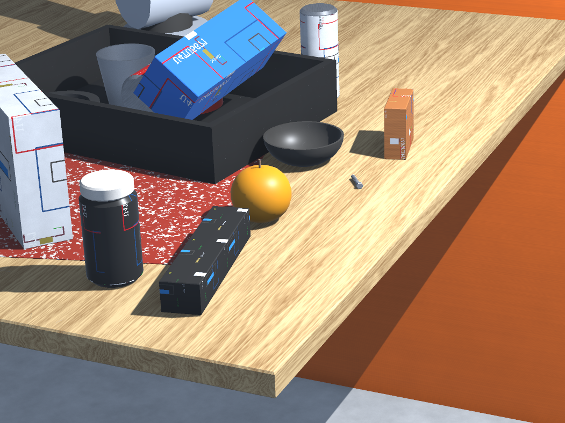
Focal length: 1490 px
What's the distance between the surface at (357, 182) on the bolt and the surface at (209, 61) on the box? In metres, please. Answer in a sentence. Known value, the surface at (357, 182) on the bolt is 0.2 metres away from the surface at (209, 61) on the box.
I get 0.2 metres.
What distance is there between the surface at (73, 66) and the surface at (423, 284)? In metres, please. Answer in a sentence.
I get 0.67 metres.
